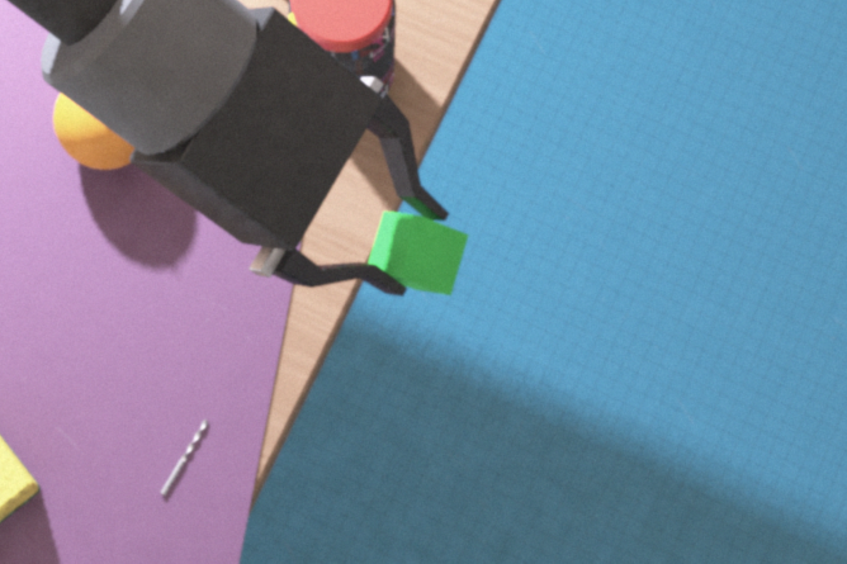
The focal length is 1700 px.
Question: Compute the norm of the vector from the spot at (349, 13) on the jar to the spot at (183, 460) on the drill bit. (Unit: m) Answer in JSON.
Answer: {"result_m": 0.294}

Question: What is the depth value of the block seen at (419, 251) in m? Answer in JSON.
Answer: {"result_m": 0.735}

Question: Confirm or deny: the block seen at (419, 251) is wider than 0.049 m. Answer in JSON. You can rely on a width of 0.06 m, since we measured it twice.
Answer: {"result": true}

